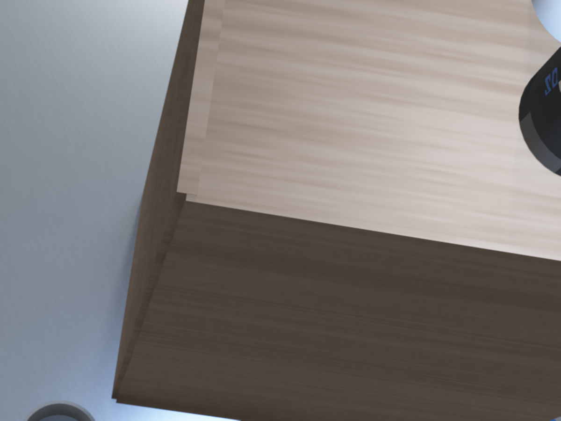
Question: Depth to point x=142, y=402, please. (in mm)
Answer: Approximately 1376 mm.

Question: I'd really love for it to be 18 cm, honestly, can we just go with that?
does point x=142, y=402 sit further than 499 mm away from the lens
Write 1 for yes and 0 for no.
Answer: 1

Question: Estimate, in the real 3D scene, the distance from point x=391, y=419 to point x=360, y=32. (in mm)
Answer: Approximately 614 mm.

